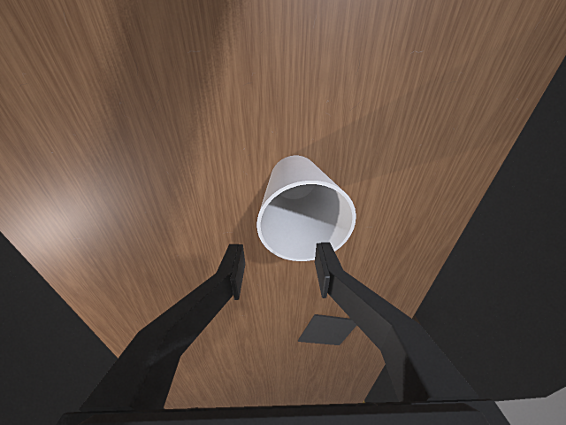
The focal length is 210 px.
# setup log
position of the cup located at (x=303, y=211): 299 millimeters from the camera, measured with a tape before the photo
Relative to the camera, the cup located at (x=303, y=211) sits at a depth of 299 millimeters.
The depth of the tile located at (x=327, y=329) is 537 millimeters.
